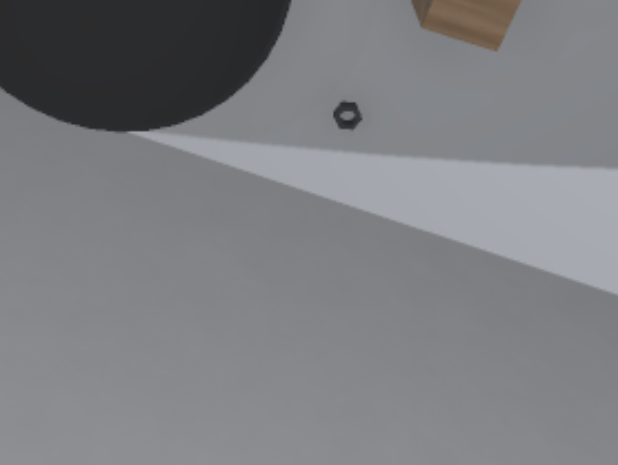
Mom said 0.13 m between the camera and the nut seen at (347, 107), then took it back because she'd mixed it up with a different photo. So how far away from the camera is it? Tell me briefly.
The nut seen at (347, 107) sits about 0.47 m away.
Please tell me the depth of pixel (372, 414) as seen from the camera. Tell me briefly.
Close to 0.82 m.
